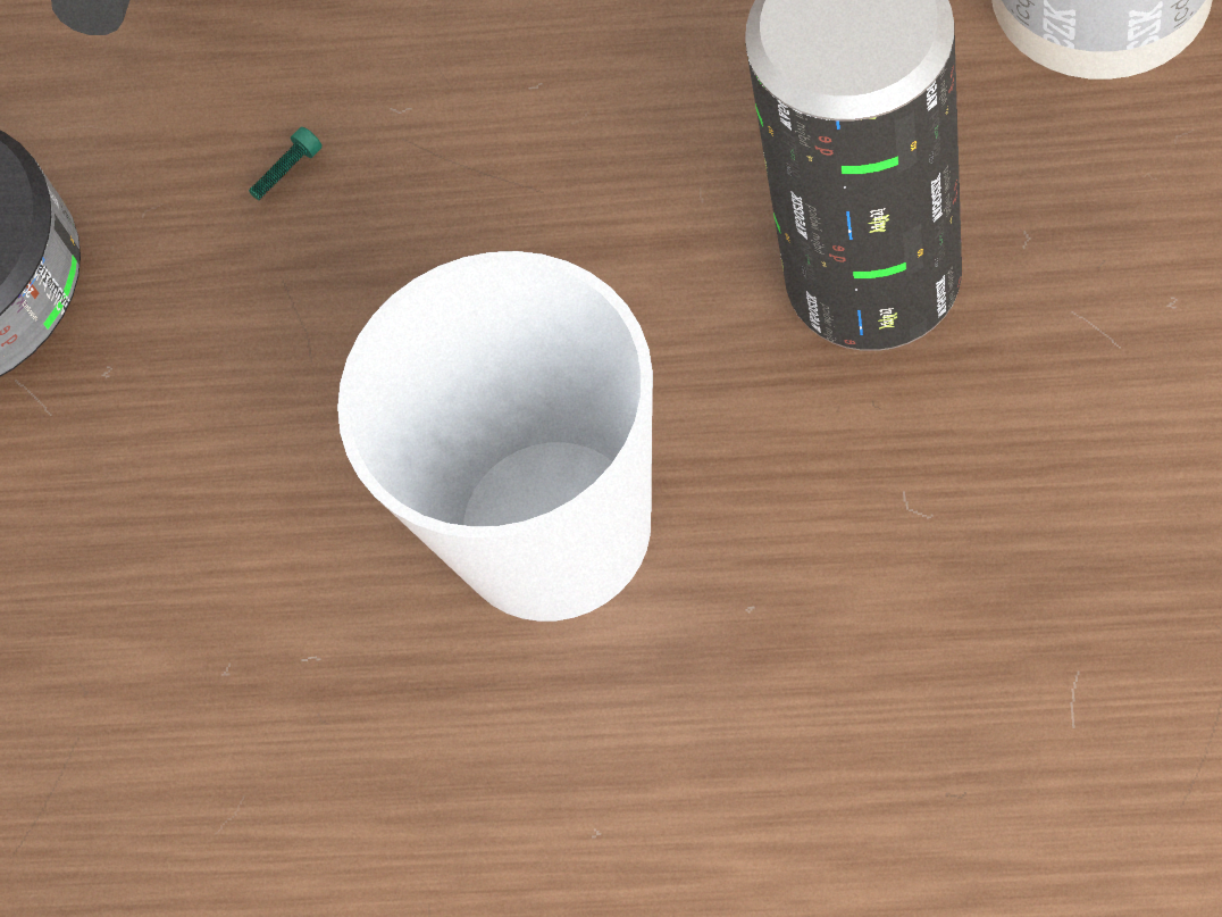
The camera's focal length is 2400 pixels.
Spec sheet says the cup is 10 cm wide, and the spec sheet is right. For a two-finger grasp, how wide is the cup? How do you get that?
Physical size ≈ 10.0 cm (your figure)
Answer: 10.0 cm
